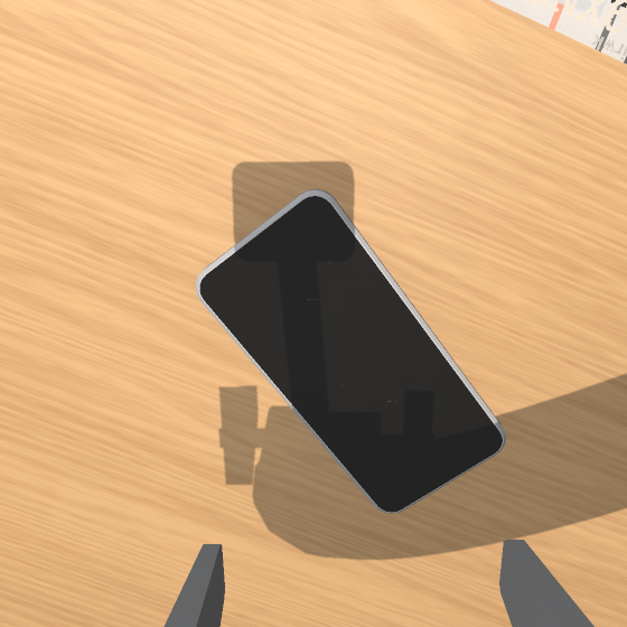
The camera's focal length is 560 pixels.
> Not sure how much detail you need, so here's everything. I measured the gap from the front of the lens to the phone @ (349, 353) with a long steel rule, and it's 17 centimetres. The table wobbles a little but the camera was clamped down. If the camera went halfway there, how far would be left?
8.5 centimetres
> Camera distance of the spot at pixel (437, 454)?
~18 centimetres
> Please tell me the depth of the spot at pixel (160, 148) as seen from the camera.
~15.9 centimetres
